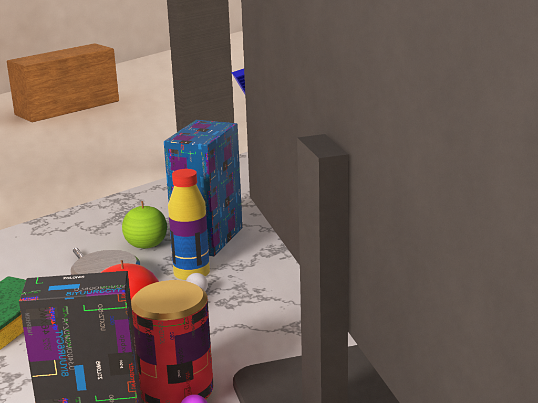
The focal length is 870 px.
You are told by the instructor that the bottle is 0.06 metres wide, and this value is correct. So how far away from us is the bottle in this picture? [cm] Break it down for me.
Physical size = 6.0 cm (your figure)
Edge pixels: (170, 225), (206, 222)
Size in the image = sqrt((206 - 170)**2 + (225 - 222)**2) = 36 px
Depth = focal length * physical size / size in the image = 870 * 6.0 / 36 = 145.0 cm
